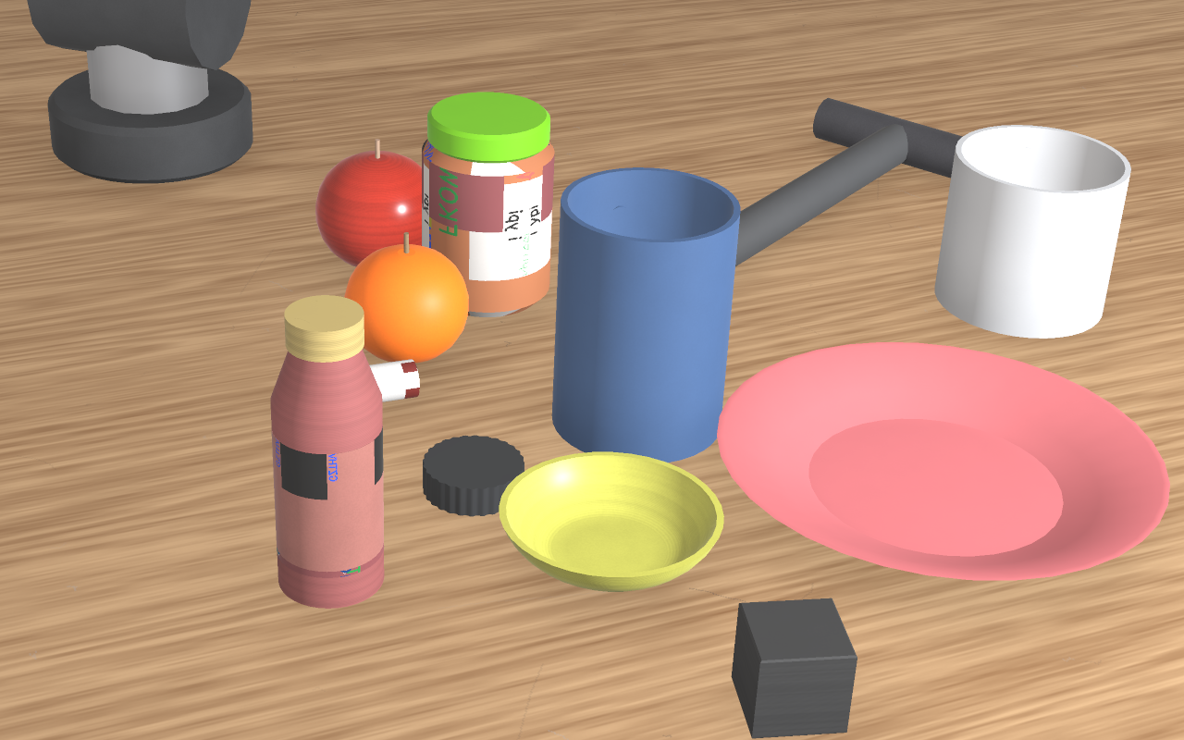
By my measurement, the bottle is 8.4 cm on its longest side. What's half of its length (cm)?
4.2 centimetres
